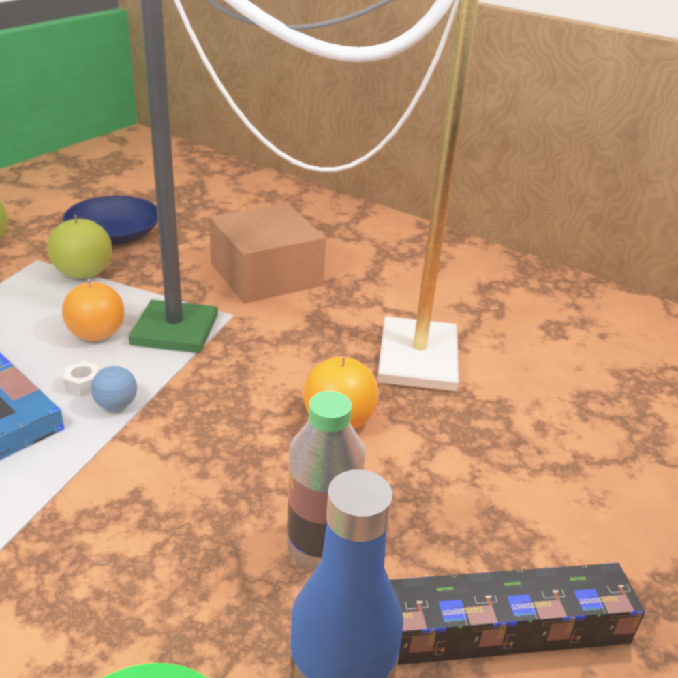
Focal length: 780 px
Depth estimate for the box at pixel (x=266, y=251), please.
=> around 90.2 cm
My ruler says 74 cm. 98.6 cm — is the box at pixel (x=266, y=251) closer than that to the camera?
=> yes
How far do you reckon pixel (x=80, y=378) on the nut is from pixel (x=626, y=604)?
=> around 43 cm
